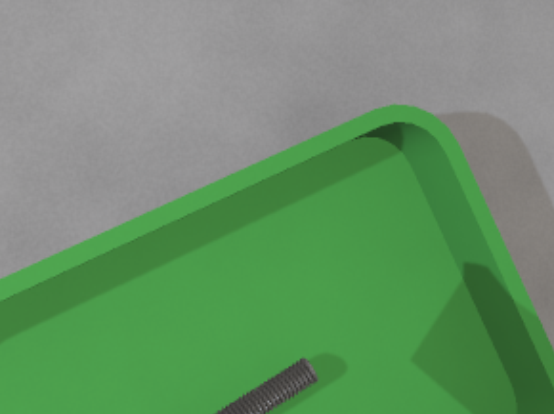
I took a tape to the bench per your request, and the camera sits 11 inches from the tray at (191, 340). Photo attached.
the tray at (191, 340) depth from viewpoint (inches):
11
